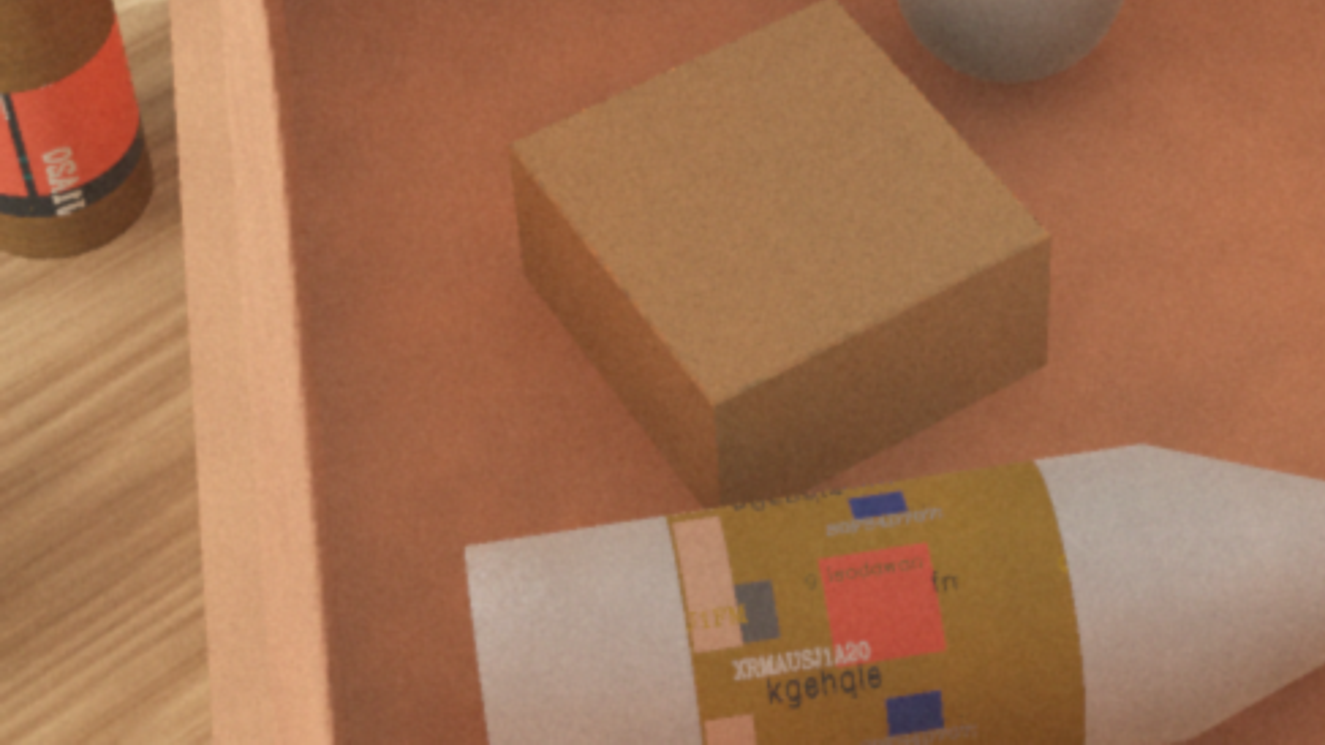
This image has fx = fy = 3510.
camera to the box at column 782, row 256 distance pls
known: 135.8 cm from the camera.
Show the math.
Distance ≈ 135.8 cm, as given
So the depth is 135.8 cm.
